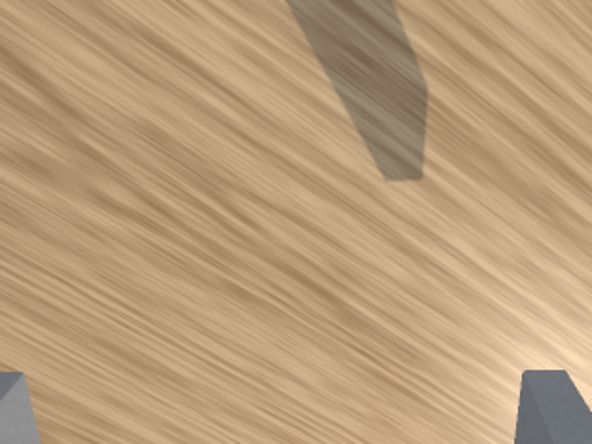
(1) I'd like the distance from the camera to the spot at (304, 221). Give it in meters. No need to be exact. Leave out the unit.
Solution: 0.16
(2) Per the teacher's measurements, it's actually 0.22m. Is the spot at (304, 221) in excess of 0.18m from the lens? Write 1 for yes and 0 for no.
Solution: 1
